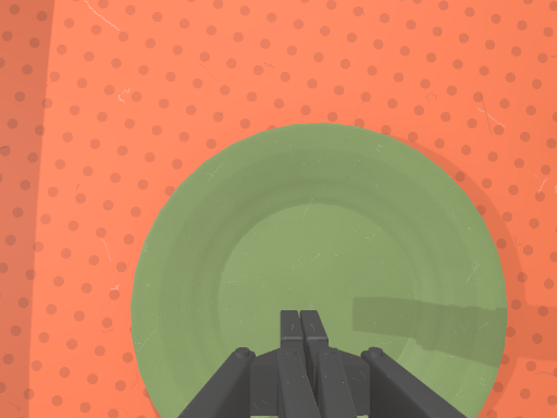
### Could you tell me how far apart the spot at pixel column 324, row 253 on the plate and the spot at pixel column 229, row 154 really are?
78 millimeters

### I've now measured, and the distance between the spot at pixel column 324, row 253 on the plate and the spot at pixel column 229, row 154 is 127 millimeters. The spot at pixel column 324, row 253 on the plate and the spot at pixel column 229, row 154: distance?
127 millimeters

